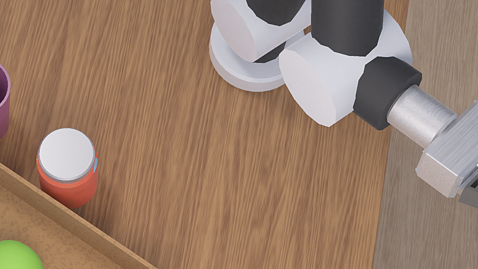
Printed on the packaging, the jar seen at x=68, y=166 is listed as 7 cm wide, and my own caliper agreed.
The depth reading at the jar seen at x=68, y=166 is 136 cm.
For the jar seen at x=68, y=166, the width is 7 cm.
